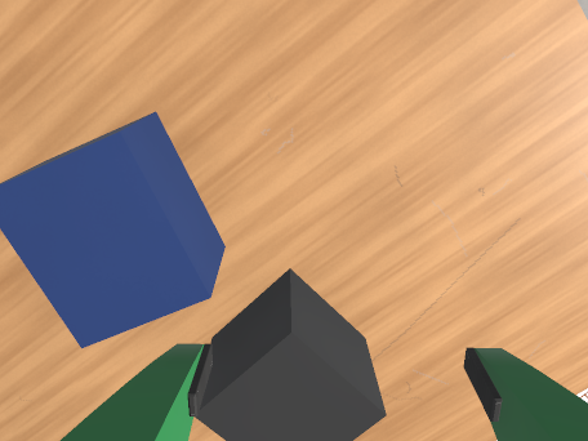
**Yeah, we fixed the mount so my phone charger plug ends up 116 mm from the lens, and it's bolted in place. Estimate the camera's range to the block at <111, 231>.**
144 mm

